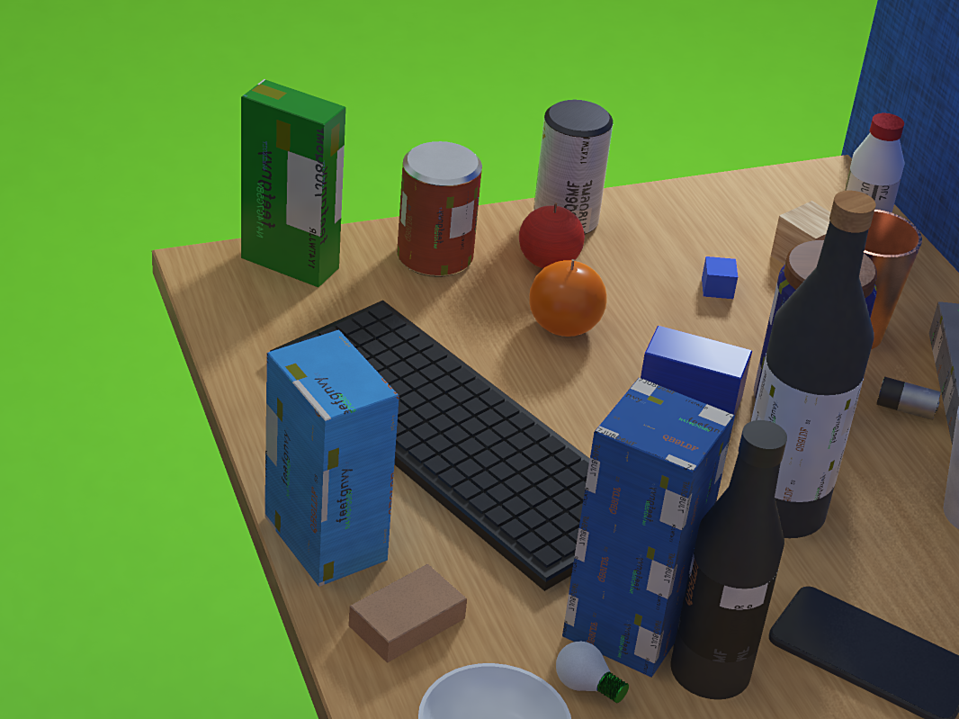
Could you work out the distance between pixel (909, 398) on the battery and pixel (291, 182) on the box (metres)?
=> ~0.58 m
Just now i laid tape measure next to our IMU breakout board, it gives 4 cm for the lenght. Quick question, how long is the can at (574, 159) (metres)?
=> ~0.1 m
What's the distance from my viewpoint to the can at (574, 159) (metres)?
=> ~1.77 m
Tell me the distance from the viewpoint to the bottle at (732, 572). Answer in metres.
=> ~1.29 m
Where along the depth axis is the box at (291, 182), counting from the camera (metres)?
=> ~1.69 m
